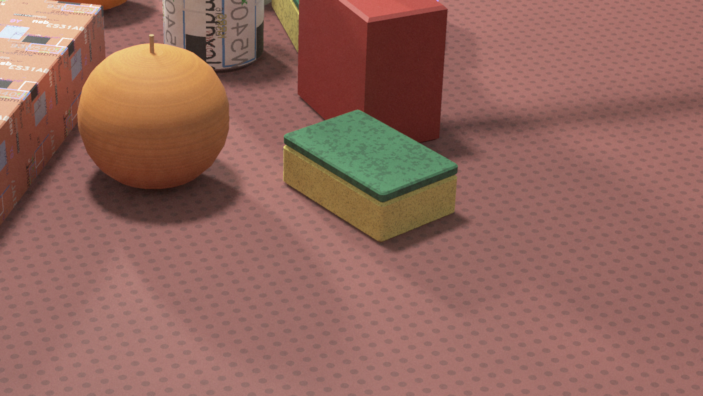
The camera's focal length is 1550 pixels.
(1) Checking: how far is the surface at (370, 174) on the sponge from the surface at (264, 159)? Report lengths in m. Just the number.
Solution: 0.1
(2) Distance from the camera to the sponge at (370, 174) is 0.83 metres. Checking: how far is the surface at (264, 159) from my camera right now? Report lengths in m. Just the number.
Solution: 0.908
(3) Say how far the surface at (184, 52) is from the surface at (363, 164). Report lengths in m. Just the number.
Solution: 0.118
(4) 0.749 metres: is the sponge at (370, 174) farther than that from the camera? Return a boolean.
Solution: True
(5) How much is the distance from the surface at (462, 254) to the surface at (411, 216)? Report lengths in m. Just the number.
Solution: 0.035
